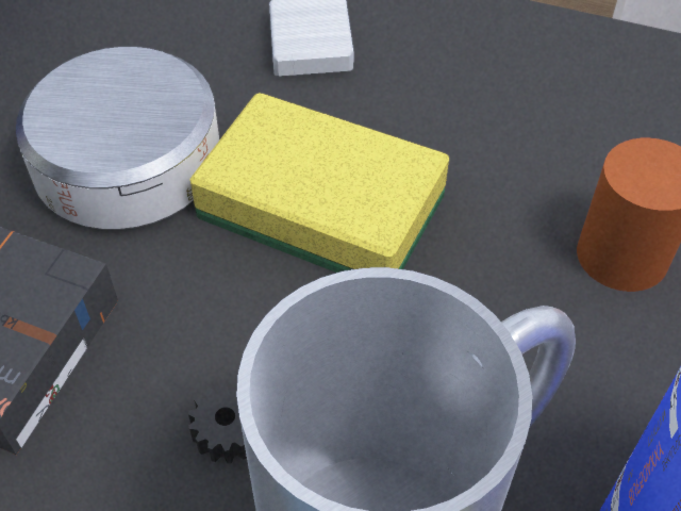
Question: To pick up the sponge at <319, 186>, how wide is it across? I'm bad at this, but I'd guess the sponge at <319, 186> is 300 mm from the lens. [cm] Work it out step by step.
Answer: Depth ≈ 38.5 cm
Edge pixels: (294, 256), (339, 119)
Apparent span = √((339 − 294)² + (256 − 119)²) = 144 px
Focal length ≈ 930 px
Physical span = depth × apparent span ÷ focal length = 38.5 × 144 ÷ 930 = 6.0 cm
